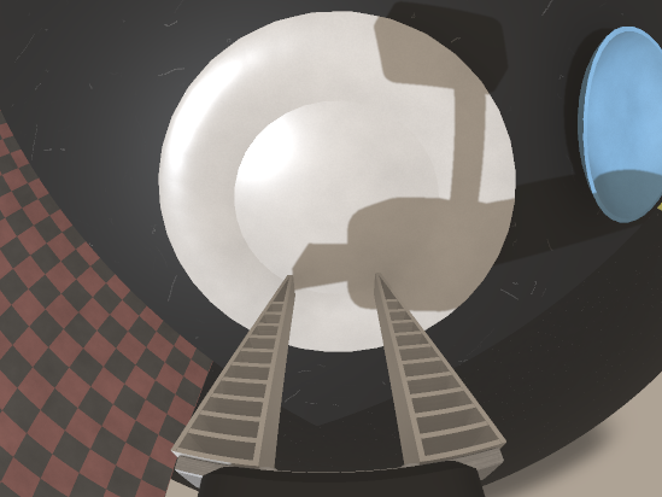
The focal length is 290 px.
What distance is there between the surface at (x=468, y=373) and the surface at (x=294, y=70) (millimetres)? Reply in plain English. The surface at (x=468, y=373) and the surface at (x=294, y=70) are 1578 millimetres apart.
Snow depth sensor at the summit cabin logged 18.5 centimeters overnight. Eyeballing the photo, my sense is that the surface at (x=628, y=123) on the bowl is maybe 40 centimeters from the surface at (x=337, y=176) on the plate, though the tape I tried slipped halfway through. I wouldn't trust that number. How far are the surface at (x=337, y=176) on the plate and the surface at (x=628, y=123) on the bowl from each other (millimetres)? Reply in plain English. From the surface at (x=337, y=176) on the plate to the surface at (x=628, y=123) on the bowl it is 205 millimetres.
